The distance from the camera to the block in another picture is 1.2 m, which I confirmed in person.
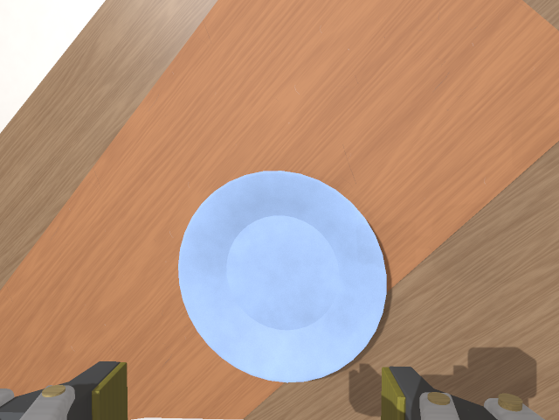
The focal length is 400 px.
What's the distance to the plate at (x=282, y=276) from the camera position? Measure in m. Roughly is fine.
I'd estimate 0.39 m.

